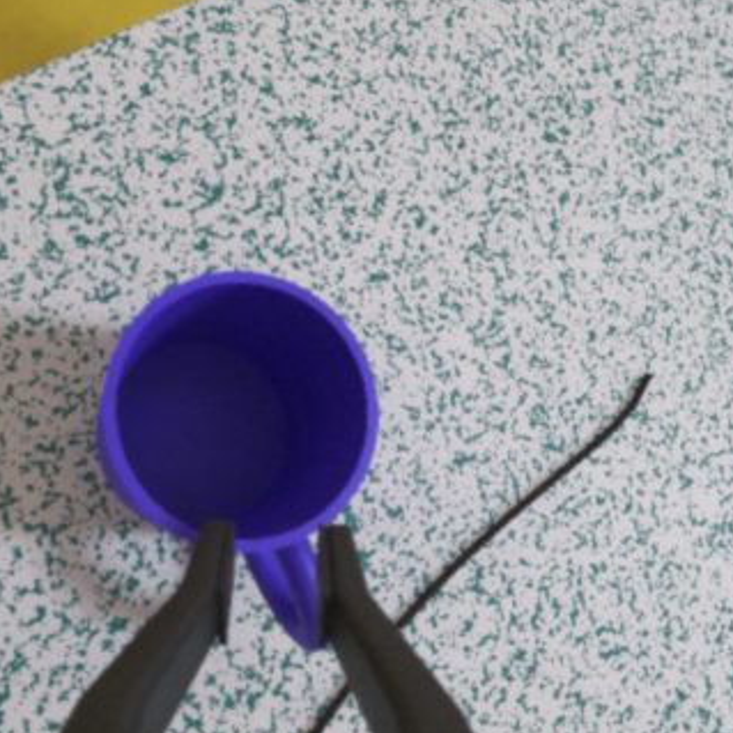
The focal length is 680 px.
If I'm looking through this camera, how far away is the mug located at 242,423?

238 mm

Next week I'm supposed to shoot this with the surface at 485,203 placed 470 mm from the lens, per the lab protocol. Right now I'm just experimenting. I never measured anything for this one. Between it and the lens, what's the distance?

301 mm

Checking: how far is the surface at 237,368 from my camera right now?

241 mm

